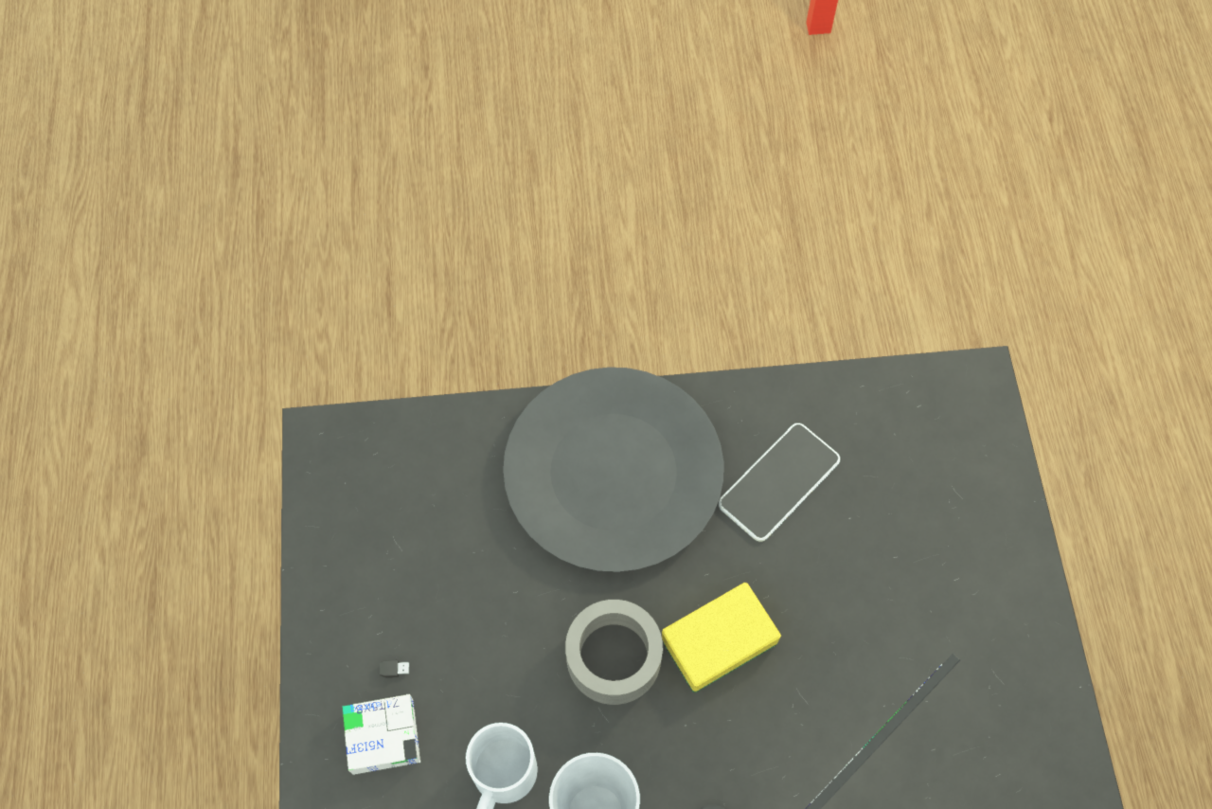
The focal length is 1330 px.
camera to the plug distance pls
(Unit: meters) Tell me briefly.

I'd say 1.49m.

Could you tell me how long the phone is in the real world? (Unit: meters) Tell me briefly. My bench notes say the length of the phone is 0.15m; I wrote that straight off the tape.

You said it's 0.15m.

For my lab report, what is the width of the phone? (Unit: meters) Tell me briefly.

0.07m wide.

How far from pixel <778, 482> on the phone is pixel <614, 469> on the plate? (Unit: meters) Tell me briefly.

I get 0.2m.

